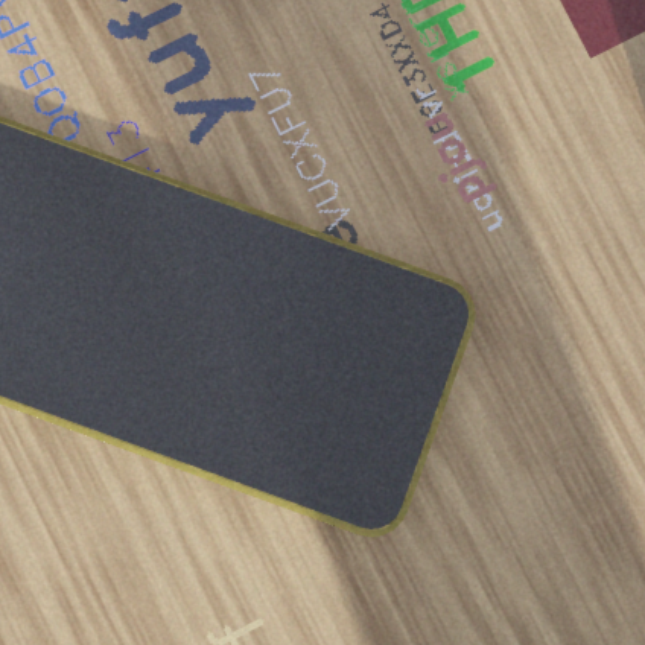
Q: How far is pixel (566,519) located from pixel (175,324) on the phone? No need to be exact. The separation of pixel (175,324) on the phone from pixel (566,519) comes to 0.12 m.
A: 0.12 m
